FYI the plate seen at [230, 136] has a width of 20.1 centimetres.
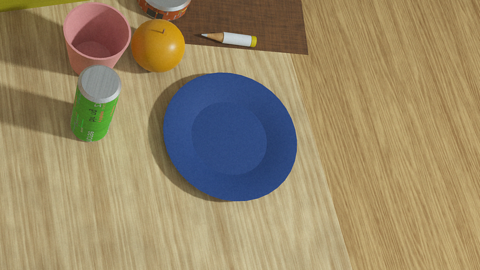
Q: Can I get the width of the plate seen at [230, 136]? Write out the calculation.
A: True span = 20.1 cm, as given
There's nothing to calculate: the width is 20.1 cm.
